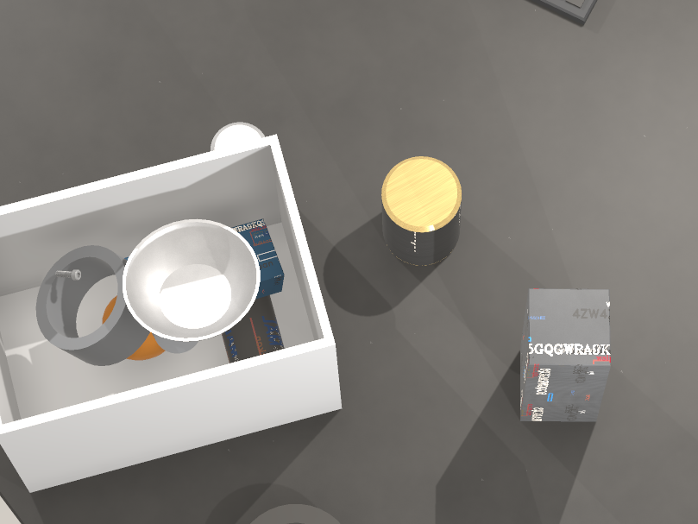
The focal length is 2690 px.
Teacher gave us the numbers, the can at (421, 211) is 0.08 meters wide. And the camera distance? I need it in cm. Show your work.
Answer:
Actual size ≈ 8.0 cm (given)
Edges: (382, 211), (460, 211)
Size in pixels = 460 - 382 = 78 px
Depth = focal length · actual size / size in pixels = 2690 · 8.0 / 78 = 275.9 cm
